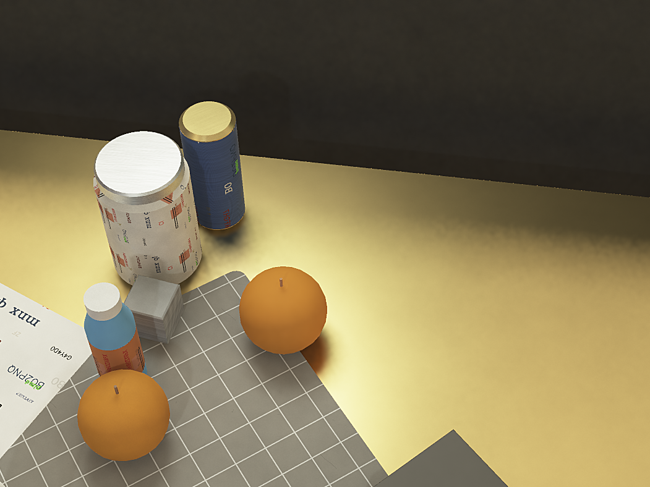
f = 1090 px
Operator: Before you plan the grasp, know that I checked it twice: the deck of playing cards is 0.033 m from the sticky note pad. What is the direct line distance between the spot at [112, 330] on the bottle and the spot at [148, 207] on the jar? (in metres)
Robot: roughly 0.117 m
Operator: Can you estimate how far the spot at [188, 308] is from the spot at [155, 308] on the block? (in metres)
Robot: roughly 0.056 m
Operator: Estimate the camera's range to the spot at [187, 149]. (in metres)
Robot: roughly 1.02 m
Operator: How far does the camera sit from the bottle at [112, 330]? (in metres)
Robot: roughly 0.914 m
